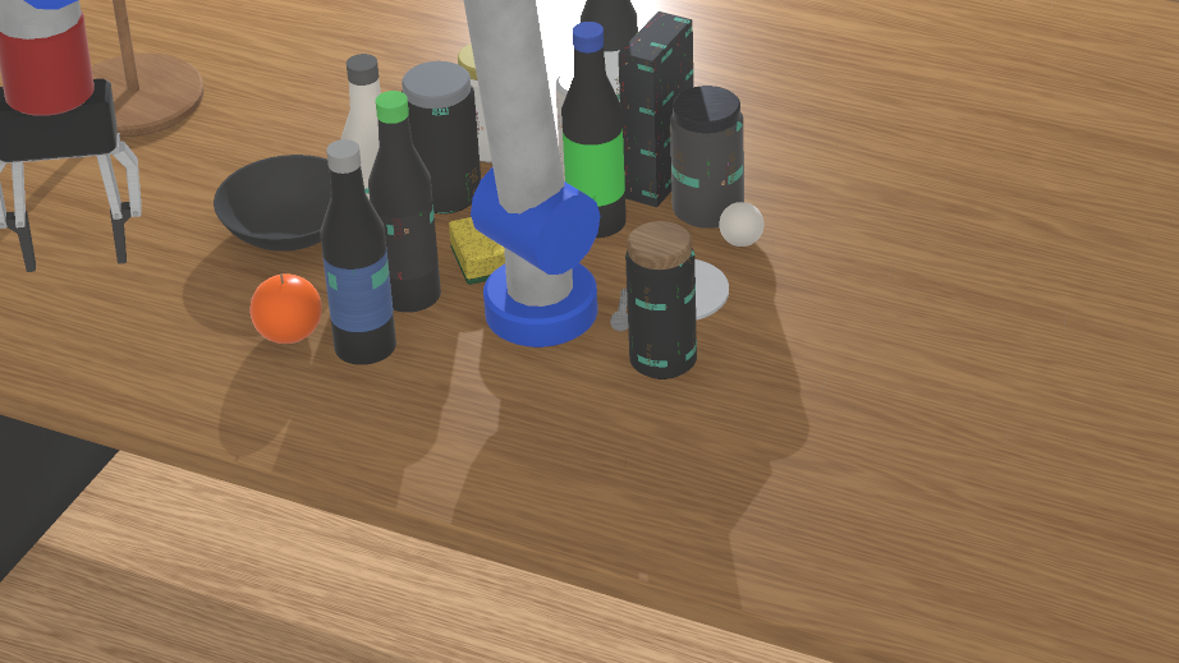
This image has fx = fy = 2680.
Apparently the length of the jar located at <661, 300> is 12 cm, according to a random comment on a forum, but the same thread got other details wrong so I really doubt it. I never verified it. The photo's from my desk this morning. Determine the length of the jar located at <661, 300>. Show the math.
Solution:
Depth ≈ 250.1 cm
Endpoints: (659, 221), (662, 378)
Apparent span = sqrt((662 - 659)^2 + (378 - 221)^2) = 157 px
Physical span = depth * apparent span / focal length = 250.1 * 157 / 2680 = 14.7 cm
